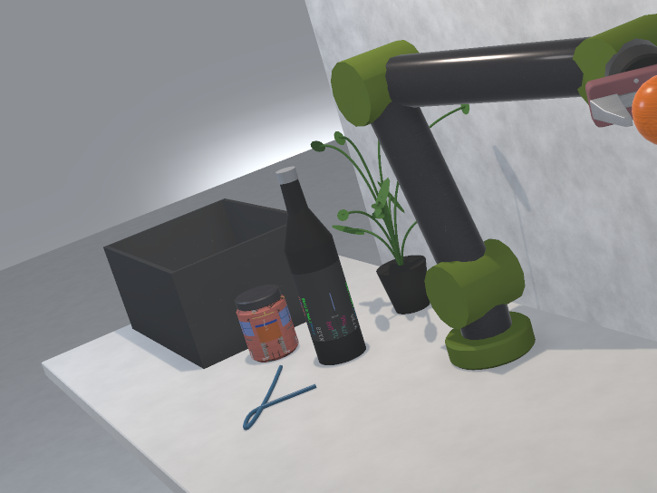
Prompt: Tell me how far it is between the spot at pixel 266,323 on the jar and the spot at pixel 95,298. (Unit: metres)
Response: Around 3.41 m

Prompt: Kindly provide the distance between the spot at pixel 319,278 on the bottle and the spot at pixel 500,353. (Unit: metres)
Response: Around 0.3 m

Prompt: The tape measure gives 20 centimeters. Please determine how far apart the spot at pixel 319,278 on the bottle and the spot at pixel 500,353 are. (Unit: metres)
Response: 0.2 m

